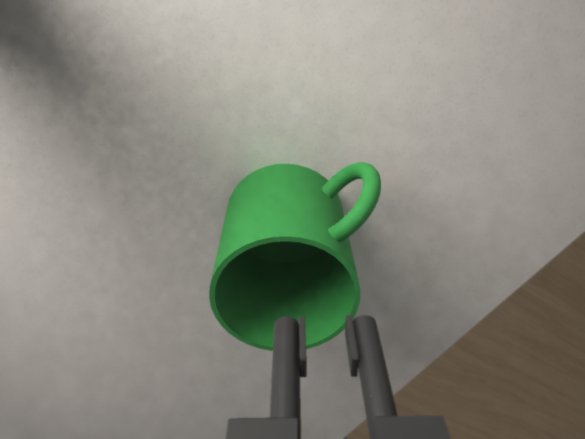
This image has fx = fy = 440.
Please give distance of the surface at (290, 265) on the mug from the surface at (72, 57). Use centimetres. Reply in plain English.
Measured in 3D, the distance from the surface at (290, 265) on the mug to the surface at (72, 57) is 19.6 cm.
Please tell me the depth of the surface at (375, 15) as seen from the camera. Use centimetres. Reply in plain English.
The surface at (375, 15) sits 25.1 cm from the camera.
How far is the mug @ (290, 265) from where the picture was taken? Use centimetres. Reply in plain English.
The mug @ (290, 265) has a depth from the camera of 33.3 cm.
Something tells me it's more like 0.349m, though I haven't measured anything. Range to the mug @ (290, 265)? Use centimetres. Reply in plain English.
The camera sees the mug @ (290, 265) at a depth of 33.3 cm.
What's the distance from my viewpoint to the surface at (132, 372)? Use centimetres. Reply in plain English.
Relative to the camera, the surface at (132, 372) sits at a depth of 40.4 cm.
